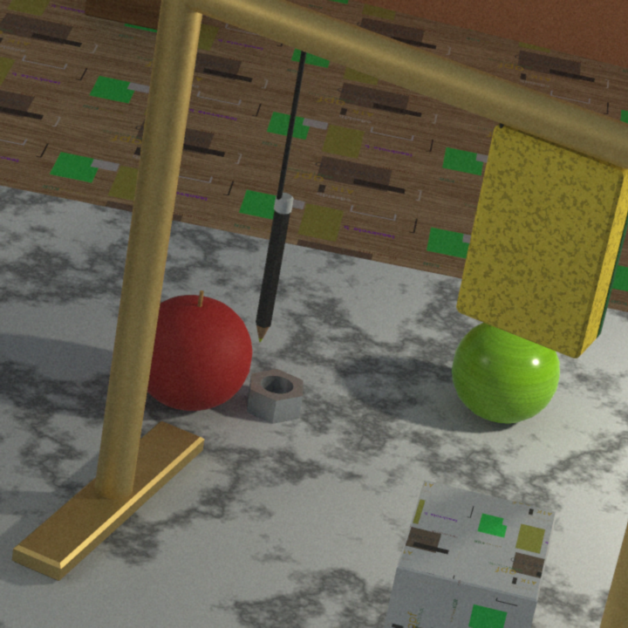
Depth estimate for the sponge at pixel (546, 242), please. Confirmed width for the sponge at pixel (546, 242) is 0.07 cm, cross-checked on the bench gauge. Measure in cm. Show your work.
0.07 cm can't be right, so I'll go by the picture.
True span ≈ 7.5 cm
Opposite edges: (473, 225), (618, 261)
Span in pixels = √((618 − 473)² + (261 − 225)²) = 149 px
Focal length ≈ 2500 px
Distance from the camera = focal length × true span / span in pixels = 2500 × 7.5 / 149 = 125.8 cm
